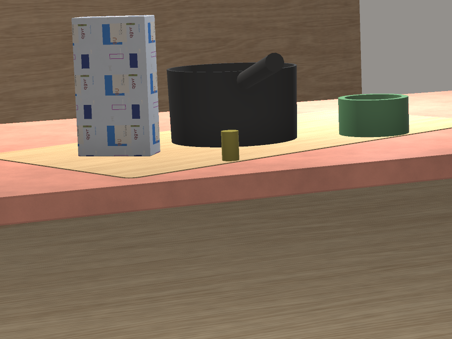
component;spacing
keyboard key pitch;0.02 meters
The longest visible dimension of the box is 0.17 meters.
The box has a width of 0.1 meters.
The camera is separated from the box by 1.6 meters.
